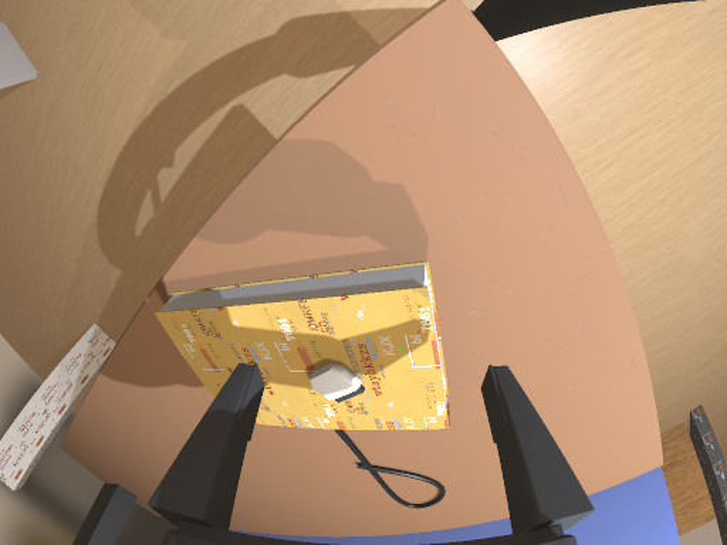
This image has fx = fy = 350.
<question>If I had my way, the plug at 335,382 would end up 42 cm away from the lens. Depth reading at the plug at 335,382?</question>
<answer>21 cm</answer>
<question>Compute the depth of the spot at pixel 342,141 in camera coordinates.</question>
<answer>16 cm</answer>
